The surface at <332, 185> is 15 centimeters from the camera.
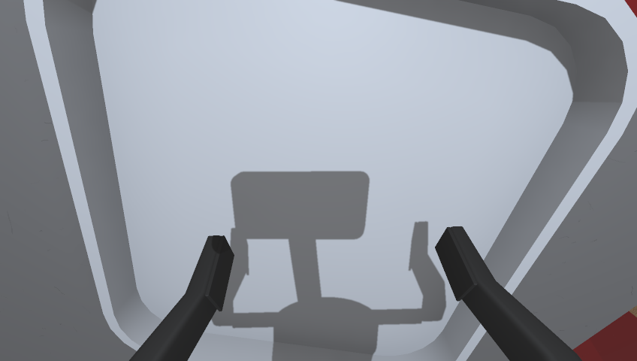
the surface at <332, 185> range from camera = 15 centimeters
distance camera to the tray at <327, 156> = 14.3 centimeters
